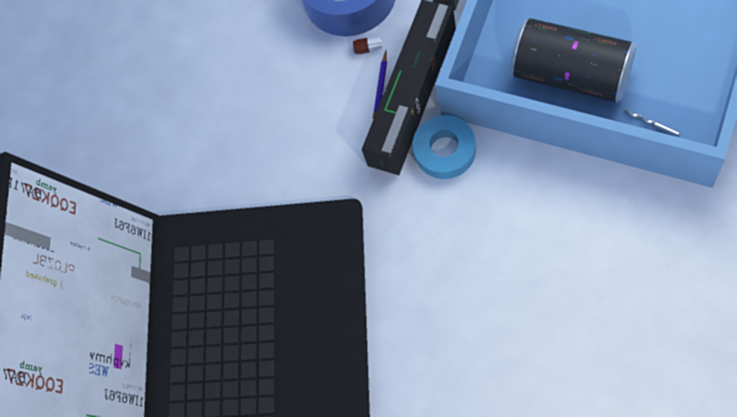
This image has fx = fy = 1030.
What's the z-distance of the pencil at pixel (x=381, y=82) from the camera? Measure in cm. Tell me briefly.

117.3 cm or so.

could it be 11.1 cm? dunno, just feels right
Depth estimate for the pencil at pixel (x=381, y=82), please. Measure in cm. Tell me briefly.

Looks like 117.3 cm.

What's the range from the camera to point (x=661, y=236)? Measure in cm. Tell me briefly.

Roughly 106.9 cm from the viewpoint.

